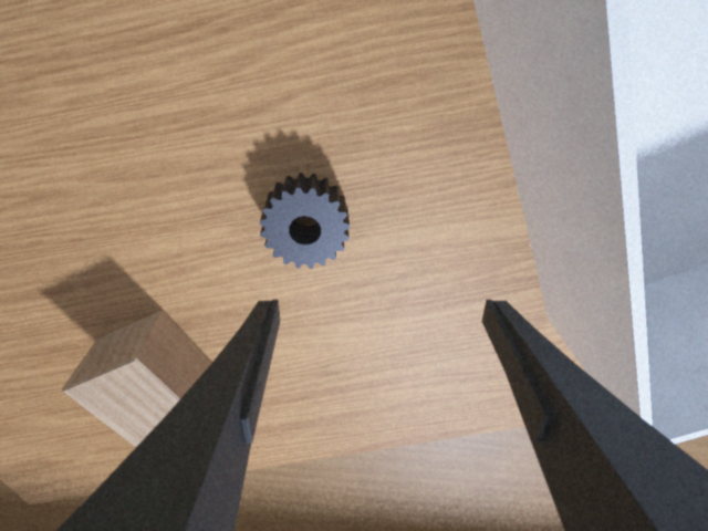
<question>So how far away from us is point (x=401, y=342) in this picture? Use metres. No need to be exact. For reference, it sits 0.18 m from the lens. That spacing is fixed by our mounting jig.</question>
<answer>0.18</answer>
